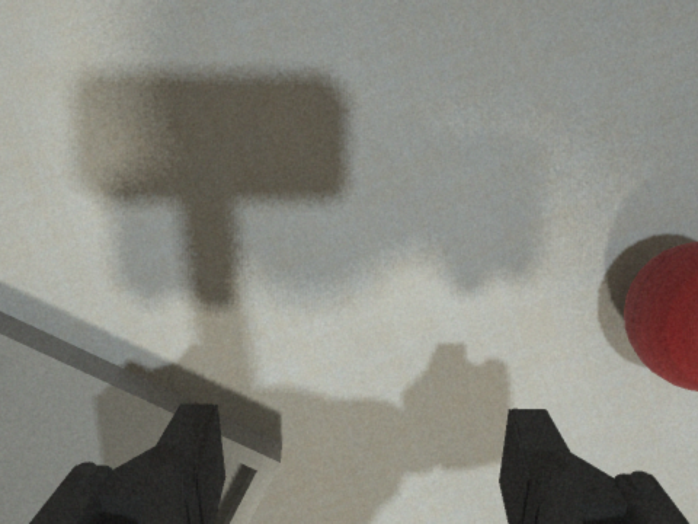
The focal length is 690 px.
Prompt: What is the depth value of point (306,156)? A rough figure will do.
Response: ~21 cm

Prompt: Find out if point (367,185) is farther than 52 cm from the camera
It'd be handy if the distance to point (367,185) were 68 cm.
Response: No

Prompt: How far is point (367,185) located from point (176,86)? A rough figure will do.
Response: ~6 cm

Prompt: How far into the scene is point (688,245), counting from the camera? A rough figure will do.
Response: ~19 cm

